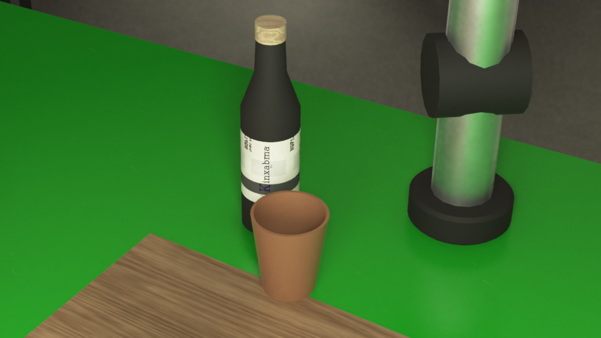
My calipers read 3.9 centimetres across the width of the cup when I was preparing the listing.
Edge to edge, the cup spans 3.9 centimetres.
